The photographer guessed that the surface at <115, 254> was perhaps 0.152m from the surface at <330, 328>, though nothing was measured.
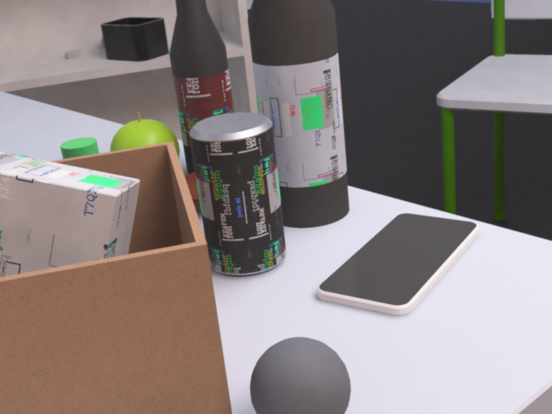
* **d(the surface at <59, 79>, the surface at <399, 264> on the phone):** 1.219m
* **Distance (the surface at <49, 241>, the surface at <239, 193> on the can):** 0.196m
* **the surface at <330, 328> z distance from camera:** 0.576m
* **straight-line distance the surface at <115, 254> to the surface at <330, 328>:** 0.169m
